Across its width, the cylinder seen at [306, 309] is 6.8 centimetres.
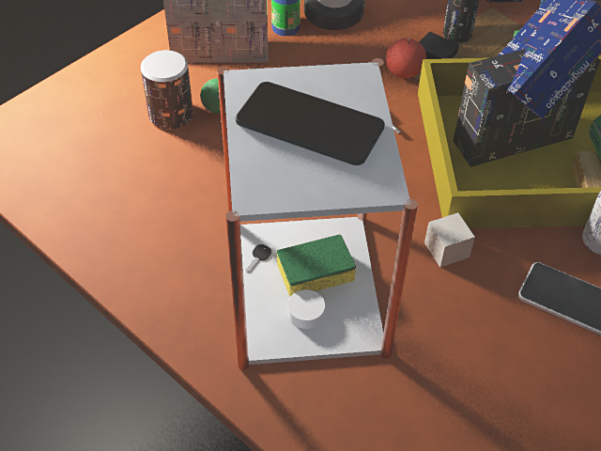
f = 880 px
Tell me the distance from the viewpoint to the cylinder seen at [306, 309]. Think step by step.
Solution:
Actual size ~ 6.8 cm, as given
Edges: (287, 309), (324, 309)
Size in pixels = 324 - 287 = 37 px
Distance = focal length * actual size / size in pixels = 880 * 6.8 / 37 = 161.7 cm
